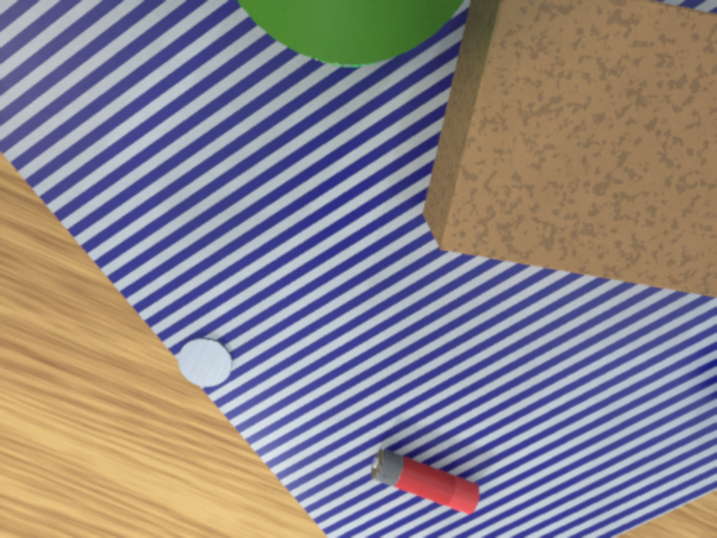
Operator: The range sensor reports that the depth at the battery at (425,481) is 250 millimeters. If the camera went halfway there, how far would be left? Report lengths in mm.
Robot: 125
